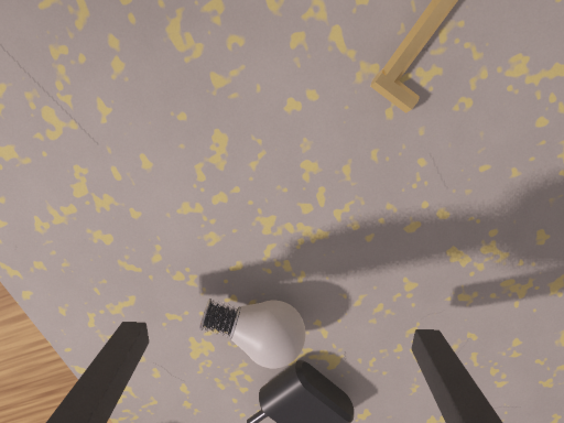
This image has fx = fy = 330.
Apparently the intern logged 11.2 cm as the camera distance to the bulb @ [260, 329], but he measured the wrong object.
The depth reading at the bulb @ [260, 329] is 12.9 cm.
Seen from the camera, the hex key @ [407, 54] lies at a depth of 10.7 cm.
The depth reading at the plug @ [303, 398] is 15 cm.
